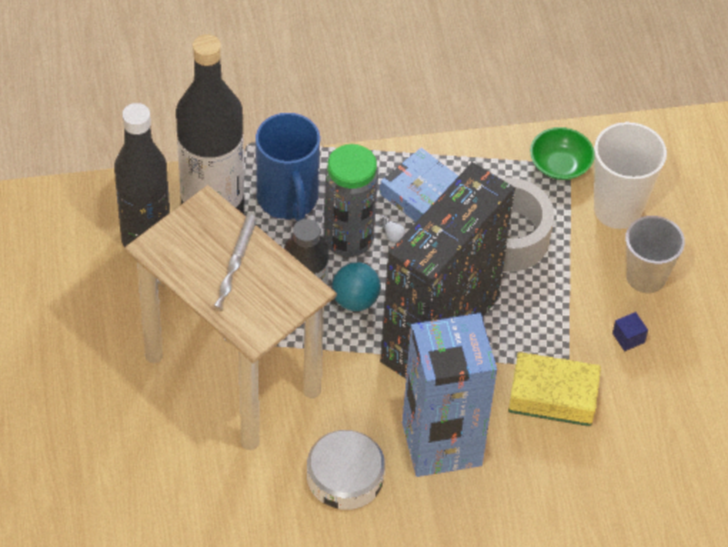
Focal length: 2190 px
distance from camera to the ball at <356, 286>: 2.49 m
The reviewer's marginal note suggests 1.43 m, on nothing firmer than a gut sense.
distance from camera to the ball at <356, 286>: 2.49 m
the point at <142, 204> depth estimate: 2.48 m
